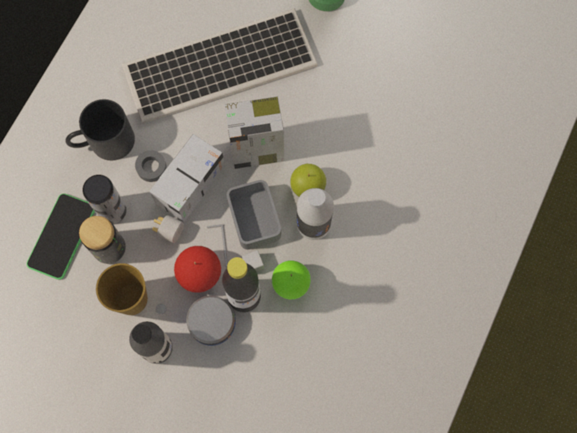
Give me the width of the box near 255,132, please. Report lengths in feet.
0.3 ft.

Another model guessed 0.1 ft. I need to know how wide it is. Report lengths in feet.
0.3 ft.

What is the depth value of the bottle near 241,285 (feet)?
4.4 ft.

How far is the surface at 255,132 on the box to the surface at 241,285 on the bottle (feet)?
0.9 ft.

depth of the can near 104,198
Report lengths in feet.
4.7 ft.

